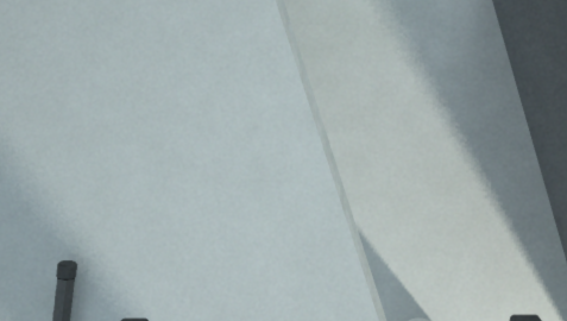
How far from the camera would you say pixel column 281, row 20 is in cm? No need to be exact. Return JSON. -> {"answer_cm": 31}
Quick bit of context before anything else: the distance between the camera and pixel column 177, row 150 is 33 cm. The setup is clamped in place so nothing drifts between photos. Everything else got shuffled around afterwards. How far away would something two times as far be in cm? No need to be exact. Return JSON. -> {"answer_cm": 66}
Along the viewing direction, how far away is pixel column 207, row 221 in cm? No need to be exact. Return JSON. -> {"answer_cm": 33}
